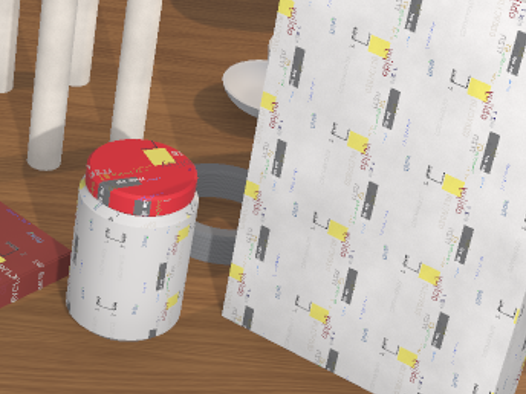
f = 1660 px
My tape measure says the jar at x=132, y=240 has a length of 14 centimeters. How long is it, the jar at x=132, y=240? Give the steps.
Physical size ≈ 14.0 cm, as given
No estimate is needed, so the answer is 14.0 cm.
